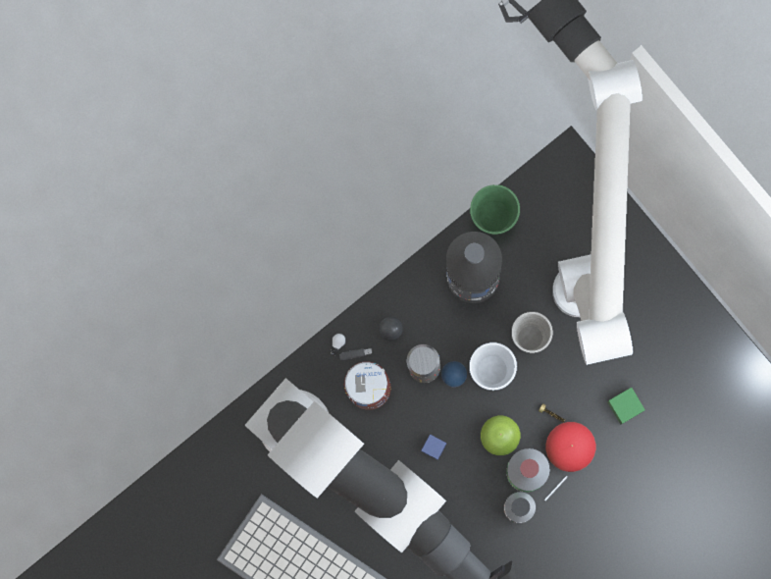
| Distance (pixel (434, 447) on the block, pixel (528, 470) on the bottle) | 0.21 meters |
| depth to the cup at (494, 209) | 3.66 meters |
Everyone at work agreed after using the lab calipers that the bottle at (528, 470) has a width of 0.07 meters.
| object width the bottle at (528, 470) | 0.07 meters |
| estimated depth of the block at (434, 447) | 3.81 meters |
